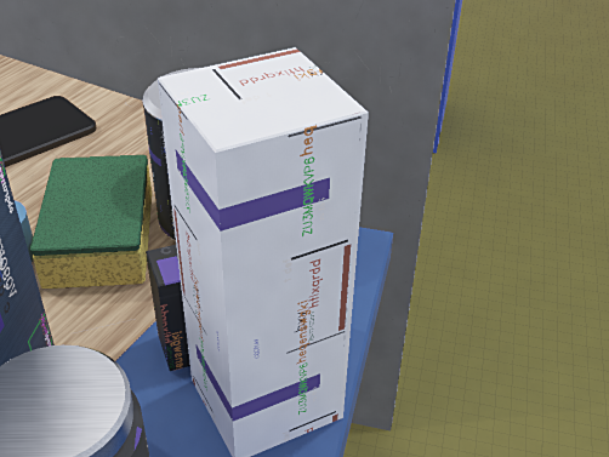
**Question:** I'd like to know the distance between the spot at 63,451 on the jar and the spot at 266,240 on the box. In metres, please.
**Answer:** 0.119 meters.

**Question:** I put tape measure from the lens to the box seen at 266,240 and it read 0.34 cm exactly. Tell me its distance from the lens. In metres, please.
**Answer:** I think there's been a mix-up: it looks like 0.339 meters, not 0.34 cm.

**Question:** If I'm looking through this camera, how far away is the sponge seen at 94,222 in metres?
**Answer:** 0.531 meters.

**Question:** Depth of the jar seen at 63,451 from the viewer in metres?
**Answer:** 0.305 meters.

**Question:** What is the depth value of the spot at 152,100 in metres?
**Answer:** 0.515 meters.

